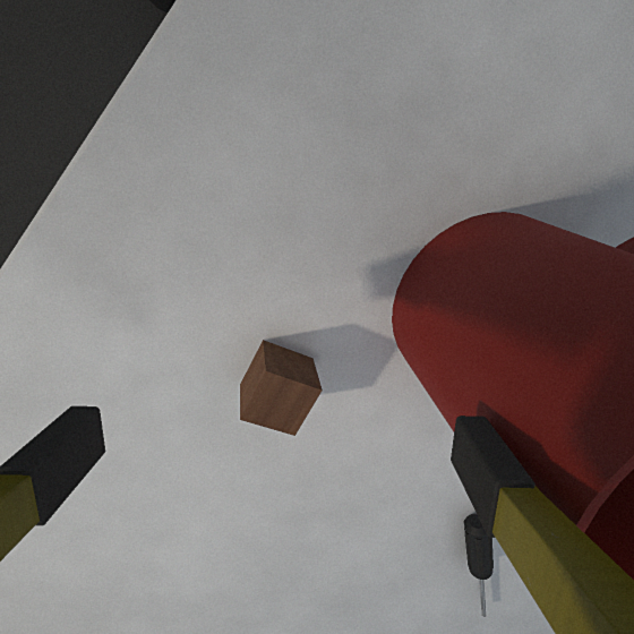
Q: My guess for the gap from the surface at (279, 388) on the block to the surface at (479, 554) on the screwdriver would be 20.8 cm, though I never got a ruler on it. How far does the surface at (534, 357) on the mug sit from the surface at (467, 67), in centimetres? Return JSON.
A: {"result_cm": 10.7}
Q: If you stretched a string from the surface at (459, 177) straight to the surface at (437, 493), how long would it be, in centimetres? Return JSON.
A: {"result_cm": 17.8}
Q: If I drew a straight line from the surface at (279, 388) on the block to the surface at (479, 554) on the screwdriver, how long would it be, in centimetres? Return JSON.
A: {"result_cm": 18.3}
